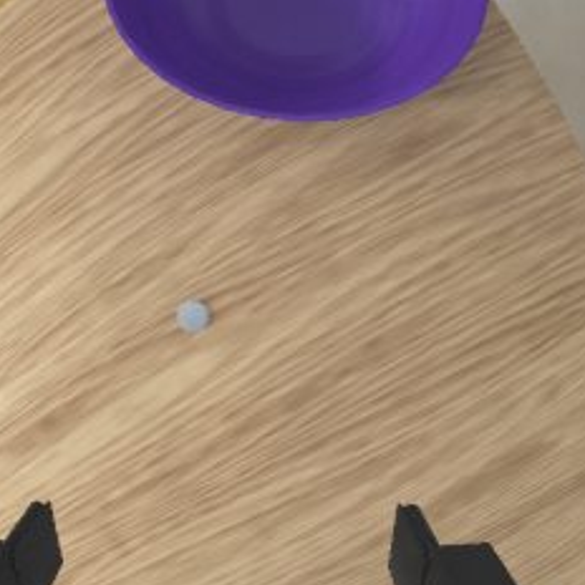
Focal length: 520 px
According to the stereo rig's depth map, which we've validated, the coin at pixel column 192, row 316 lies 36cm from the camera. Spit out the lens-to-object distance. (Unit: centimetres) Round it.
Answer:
36cm
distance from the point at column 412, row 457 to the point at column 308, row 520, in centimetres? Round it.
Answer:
approx. 10cm
